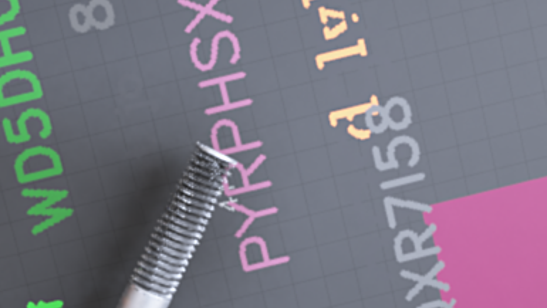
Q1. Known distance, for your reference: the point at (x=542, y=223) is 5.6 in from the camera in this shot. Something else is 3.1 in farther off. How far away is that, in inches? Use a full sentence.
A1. It works out to 8.7 in.

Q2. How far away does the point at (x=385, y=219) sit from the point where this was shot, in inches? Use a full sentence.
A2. The distance between the lens and the point at (x=385, y=219) is 5.5 in.

